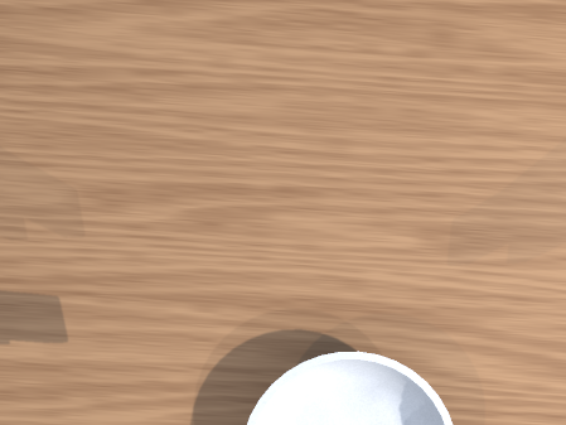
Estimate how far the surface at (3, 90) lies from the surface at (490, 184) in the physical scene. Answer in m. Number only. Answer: 0.2
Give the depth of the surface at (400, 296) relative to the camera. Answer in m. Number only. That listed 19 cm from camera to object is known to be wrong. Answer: 0.191
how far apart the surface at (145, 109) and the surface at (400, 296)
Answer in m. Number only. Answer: 0.128
